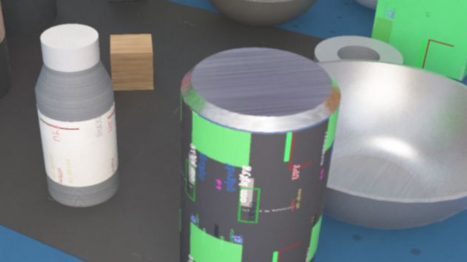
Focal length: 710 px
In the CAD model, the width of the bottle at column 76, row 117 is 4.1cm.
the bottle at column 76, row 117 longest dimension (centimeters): 10.3
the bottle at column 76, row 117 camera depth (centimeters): 37.8
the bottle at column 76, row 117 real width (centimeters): 4.1
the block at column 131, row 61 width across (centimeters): 3
